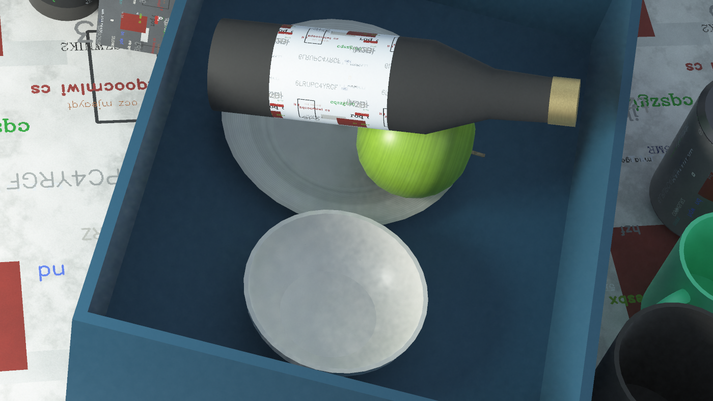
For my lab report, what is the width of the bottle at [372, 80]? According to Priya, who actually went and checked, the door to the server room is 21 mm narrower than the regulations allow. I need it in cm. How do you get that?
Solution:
Distance ≈ 110.4 cm
Endpoints: (388, 129), (398, 36)
Size in pixels = sqrt((398 - 388)^2 + (129 - 36)^2) = 94 px
Focal length ≈ 1760 px
Actual size = distance * size in pixels / focal length = 110.4 * 94 / 1760 = 5.9 cm
